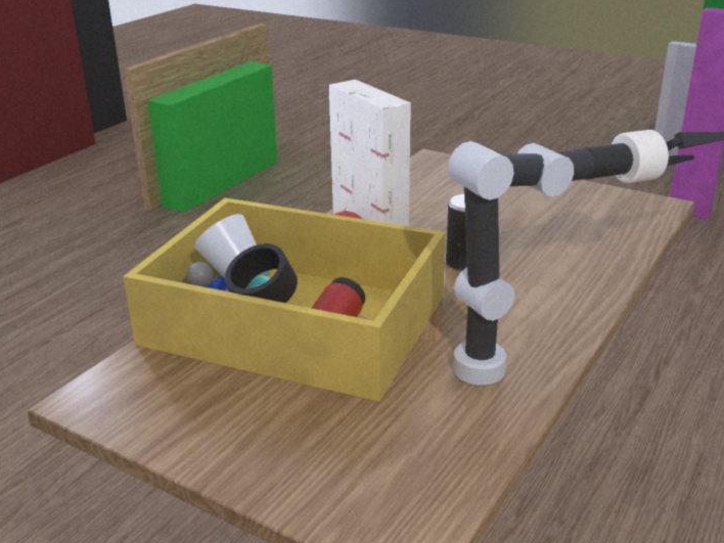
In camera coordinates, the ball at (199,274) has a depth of 129.7 cm.
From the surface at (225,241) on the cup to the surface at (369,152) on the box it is 33.6 cm.
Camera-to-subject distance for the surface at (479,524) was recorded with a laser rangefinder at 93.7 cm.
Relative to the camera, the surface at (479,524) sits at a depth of 93.7 cm.
